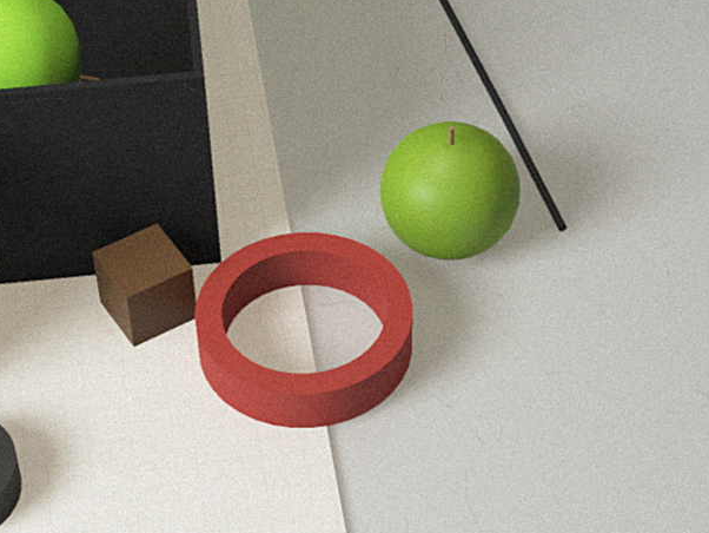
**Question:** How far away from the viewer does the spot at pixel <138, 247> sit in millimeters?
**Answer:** 966 mm

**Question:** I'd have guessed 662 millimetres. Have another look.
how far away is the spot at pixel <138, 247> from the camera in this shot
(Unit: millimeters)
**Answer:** 966 mm

